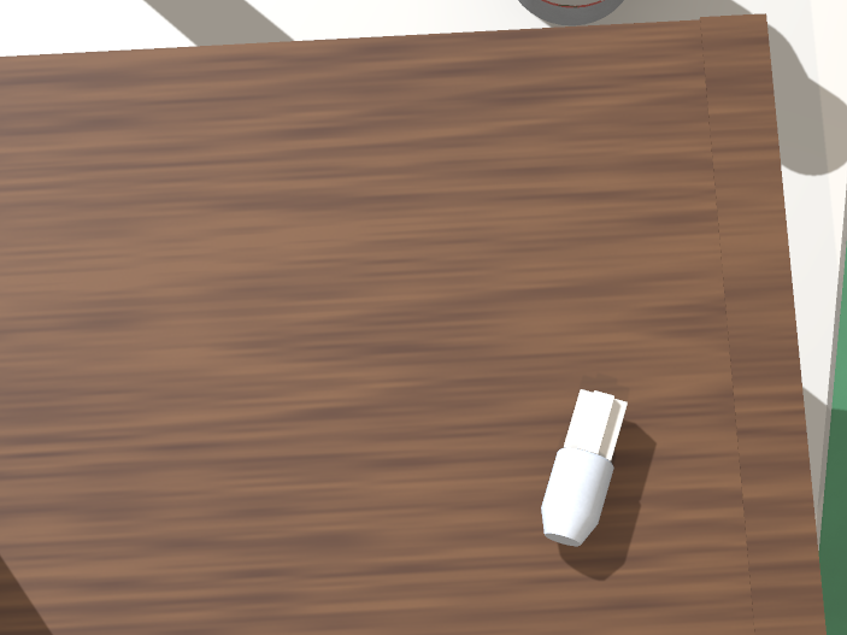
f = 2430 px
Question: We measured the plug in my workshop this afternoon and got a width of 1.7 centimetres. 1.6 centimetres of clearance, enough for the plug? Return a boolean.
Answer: false

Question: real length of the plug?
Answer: 4.7 centimetres

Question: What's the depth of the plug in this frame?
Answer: 71.1 centimetres

